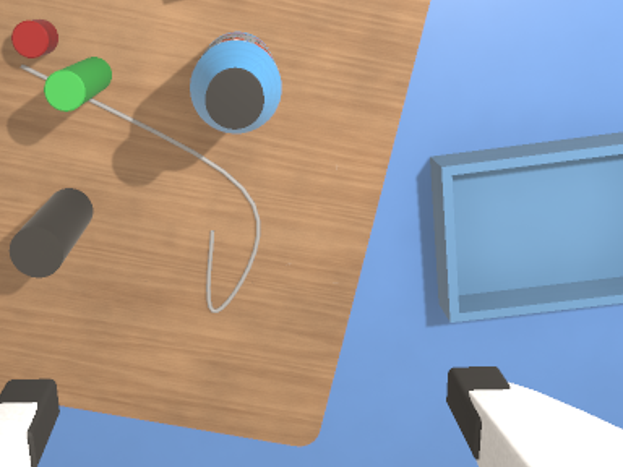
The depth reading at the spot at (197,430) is 22.5 in.
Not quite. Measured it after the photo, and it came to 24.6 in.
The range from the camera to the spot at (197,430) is 24.6 in.
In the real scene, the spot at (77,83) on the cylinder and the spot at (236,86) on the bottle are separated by 4.7 in, point to point.
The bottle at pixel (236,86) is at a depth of 14.6 in.
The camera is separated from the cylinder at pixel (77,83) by 16.5 in.
